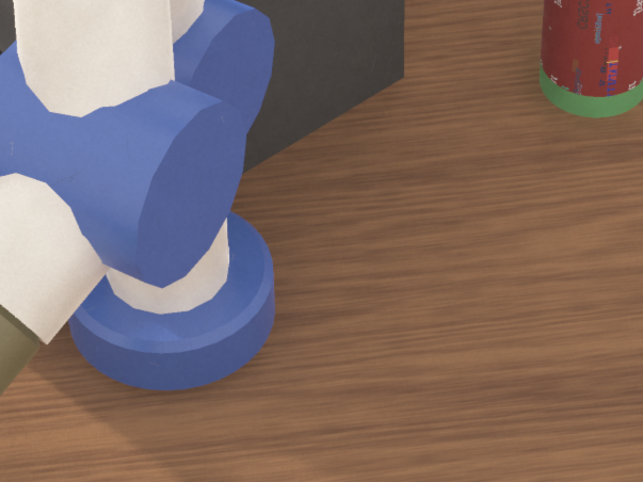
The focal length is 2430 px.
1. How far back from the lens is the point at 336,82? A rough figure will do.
~126 centimetres
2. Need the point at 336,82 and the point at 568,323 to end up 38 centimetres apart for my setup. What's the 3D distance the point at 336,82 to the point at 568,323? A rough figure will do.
~19 centimetres
